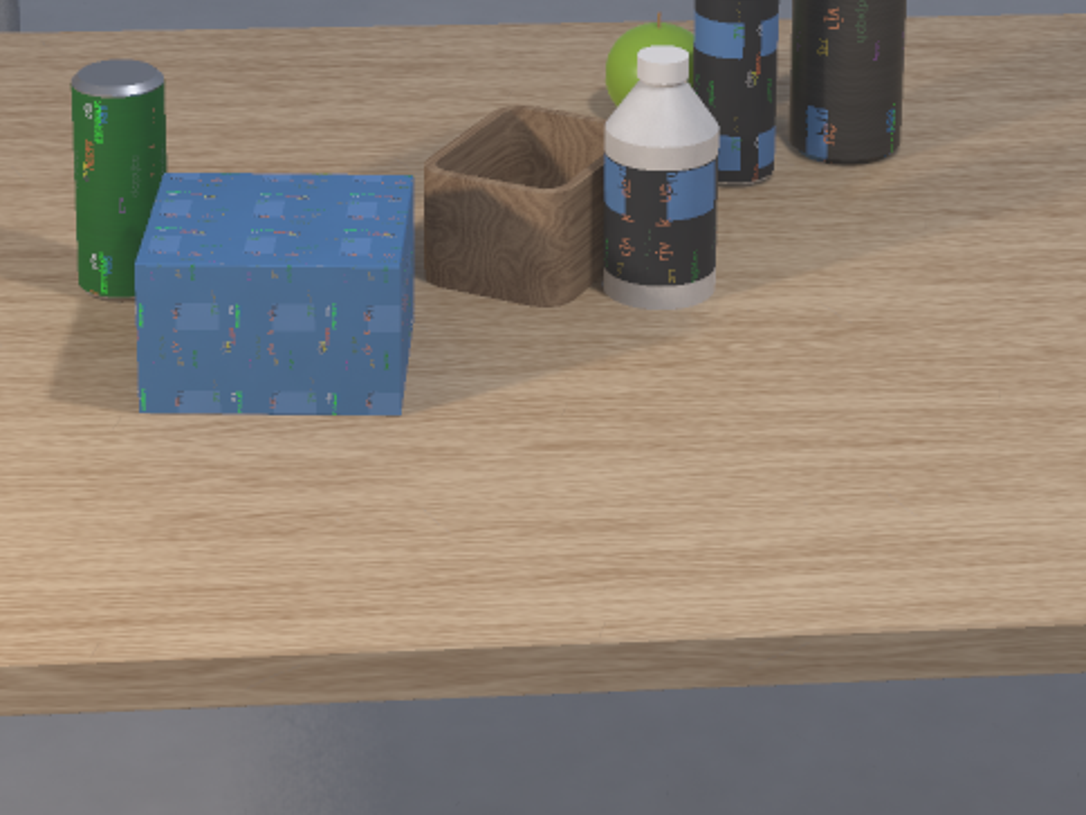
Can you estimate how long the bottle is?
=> About 0.15 m.
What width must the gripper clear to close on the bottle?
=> 0.07 m or so.
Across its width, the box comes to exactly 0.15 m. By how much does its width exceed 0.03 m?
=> Going by the figure you gave, it's 0.12 m.
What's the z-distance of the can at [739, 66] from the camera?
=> The depth is 2.26 m.
